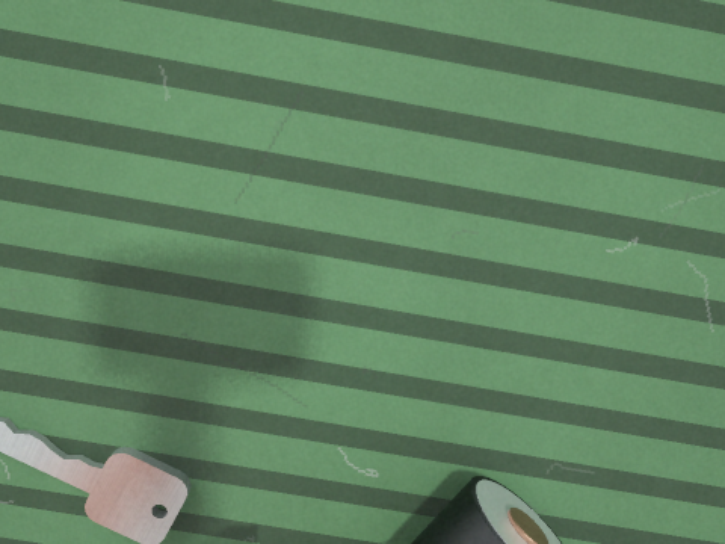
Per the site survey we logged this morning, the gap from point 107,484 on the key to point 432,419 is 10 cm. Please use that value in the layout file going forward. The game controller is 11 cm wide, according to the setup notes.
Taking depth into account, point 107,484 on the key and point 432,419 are 10 cm apart.
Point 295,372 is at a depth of 19 cm.
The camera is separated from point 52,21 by 17 cm.
